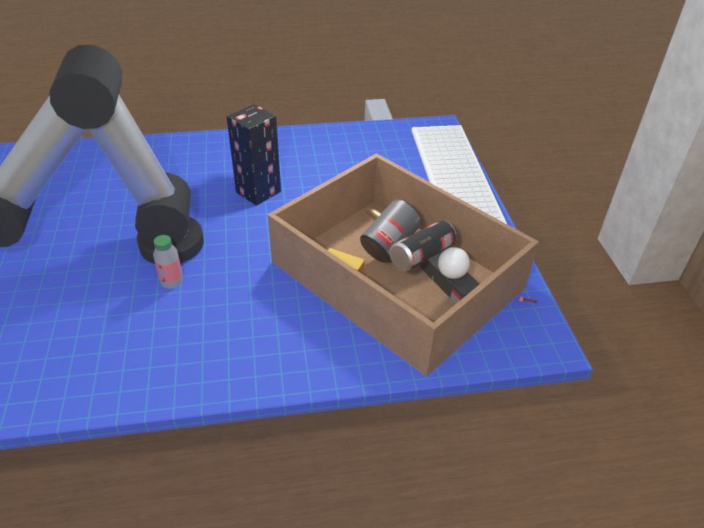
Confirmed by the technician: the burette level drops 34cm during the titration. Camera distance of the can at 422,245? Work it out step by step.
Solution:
Actual size ≈ 4.9 cm
Edge pixels: (416, 233), (429, 257)
Size in the image = √((429 - 416)² + (257 - 233)²) = 27 px
Focal length ≈ 640 px
Depth = focal length · actual size / size in the image = 640 · 4.9 / 27 = 116.1 cm
